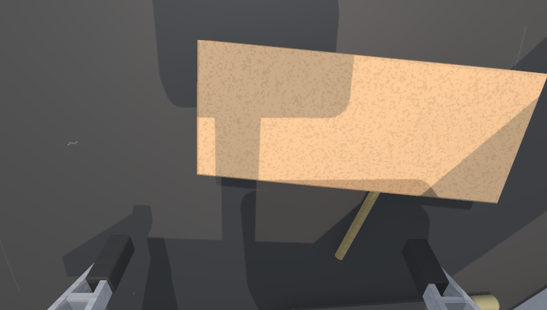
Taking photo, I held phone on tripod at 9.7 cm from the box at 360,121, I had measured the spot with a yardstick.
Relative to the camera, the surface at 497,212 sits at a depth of 13.1 cm.
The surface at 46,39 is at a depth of 11.3 cm.
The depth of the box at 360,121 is 9.7 cm.
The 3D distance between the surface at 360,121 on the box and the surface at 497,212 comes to 8.5 cm.
